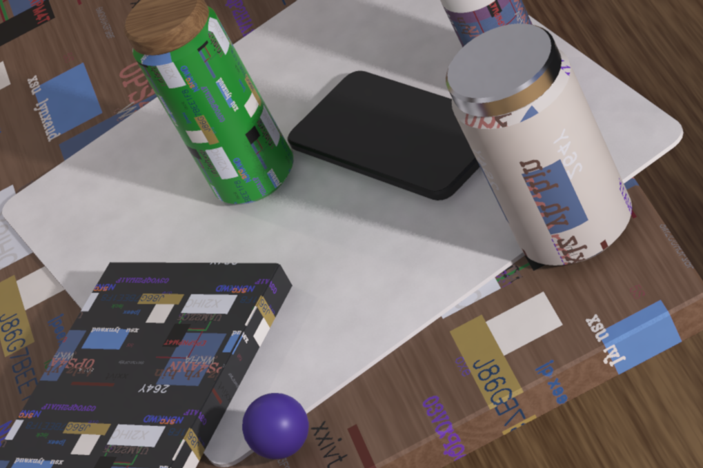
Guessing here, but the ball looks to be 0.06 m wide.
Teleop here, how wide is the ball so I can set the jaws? About 0.04 m.
